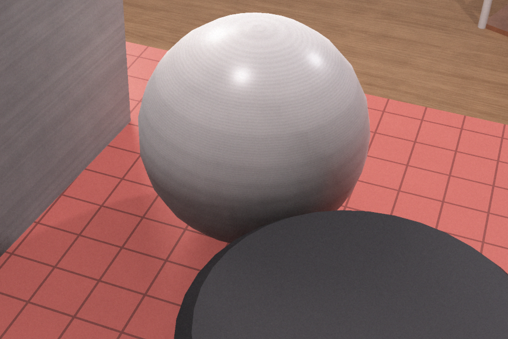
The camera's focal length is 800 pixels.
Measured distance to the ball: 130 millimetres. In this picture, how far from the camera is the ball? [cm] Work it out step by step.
Depth = 13.0 cm (given)
There's nothing to calculate: the depth is 13.0 cm.
